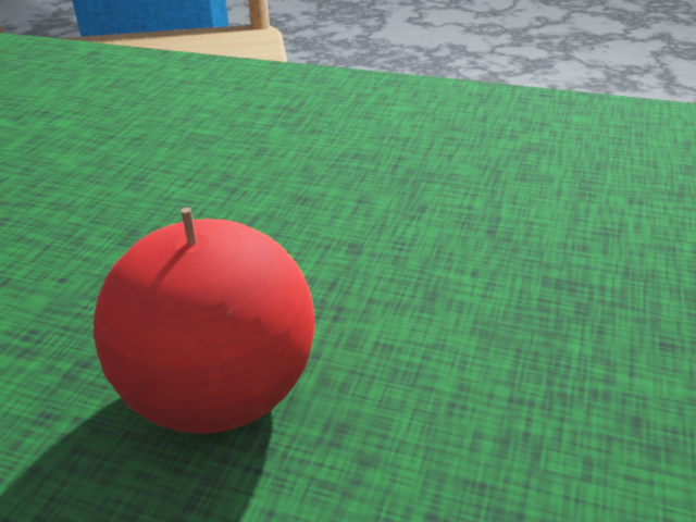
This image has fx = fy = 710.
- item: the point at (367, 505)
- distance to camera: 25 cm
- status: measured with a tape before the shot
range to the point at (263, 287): 24 cm
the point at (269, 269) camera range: 25 cm
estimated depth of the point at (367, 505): 25 cm
